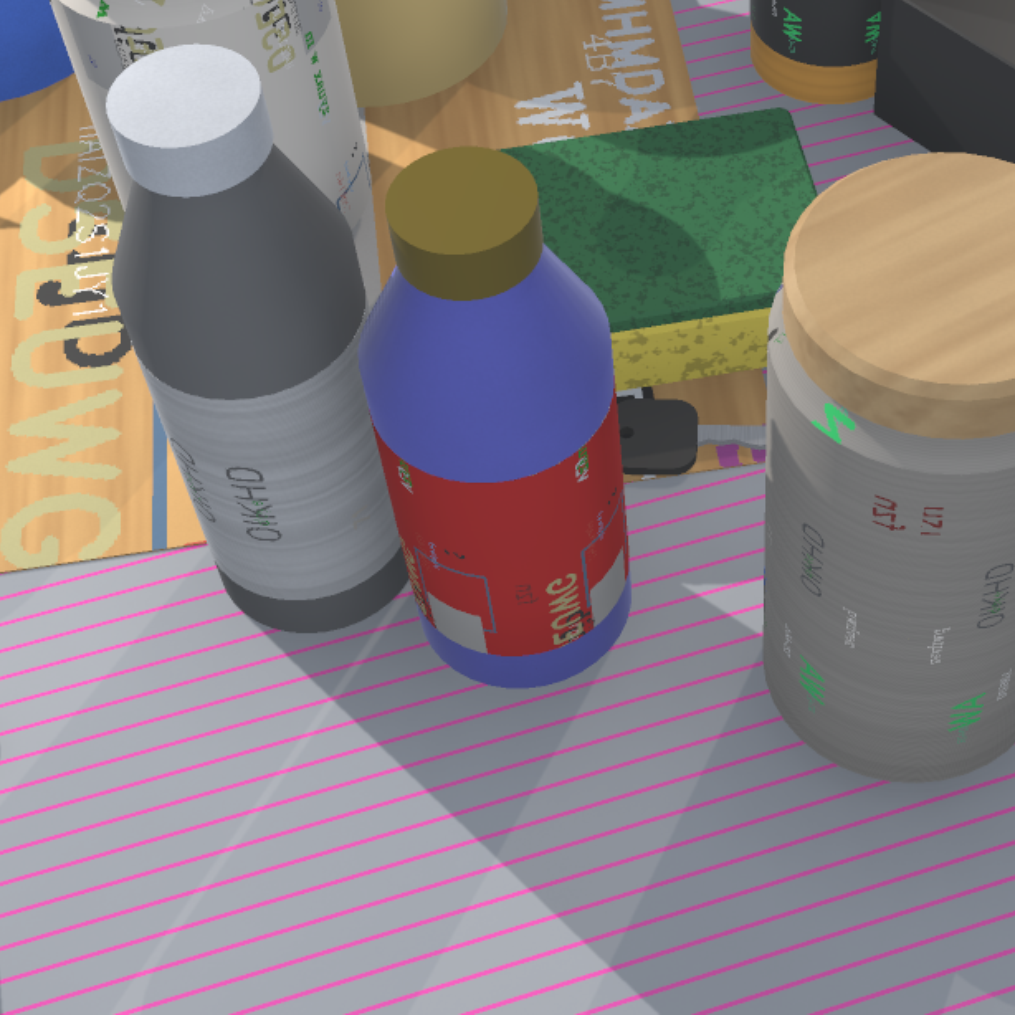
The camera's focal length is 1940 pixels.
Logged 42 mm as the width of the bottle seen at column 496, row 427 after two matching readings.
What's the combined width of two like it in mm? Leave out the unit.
84
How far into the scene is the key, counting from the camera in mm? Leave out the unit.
424
